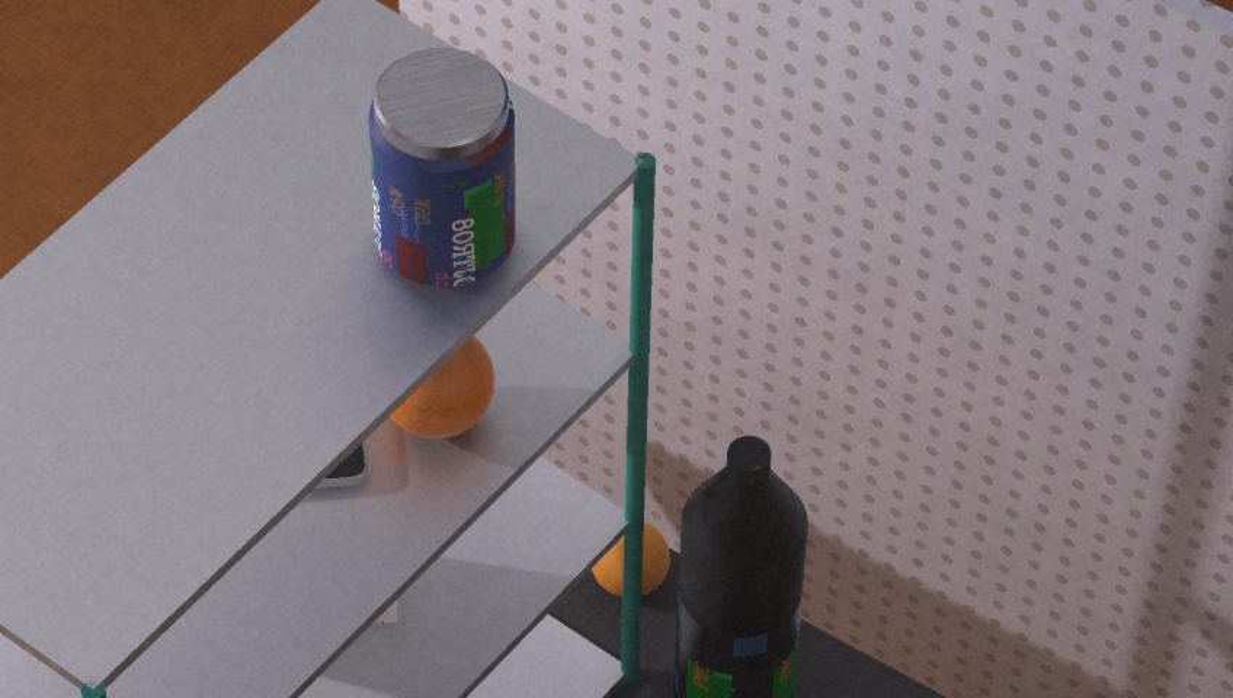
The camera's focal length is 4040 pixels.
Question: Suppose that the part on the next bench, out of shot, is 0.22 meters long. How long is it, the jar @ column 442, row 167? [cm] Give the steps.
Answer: Distance: about 244.3 cm
Edge pixels: (440, 48), (444, 285)
Span in the image = sqrt((444 - 440)^2 + (285 - 48)^2) = 237 px
Real span = distance * span in the image / focal length = 244.3 * 237 / 4040 = 14.3 cm
